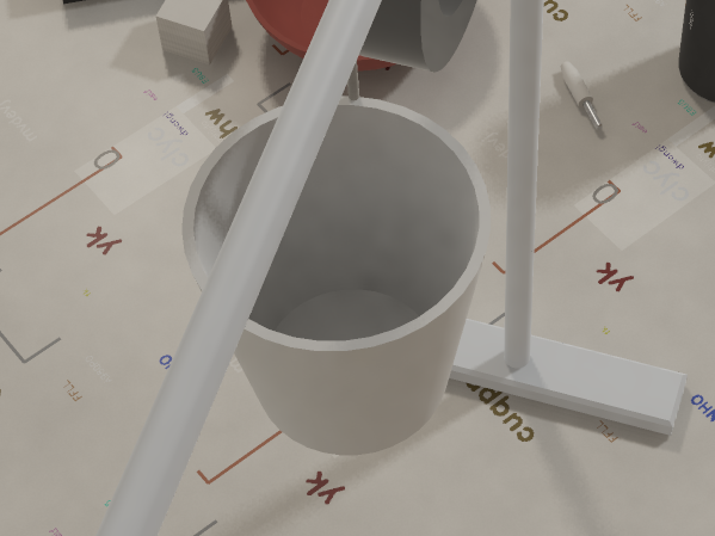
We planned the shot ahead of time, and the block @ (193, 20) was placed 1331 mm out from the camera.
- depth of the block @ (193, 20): 1331 mm
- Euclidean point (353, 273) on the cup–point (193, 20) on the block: 620 mm
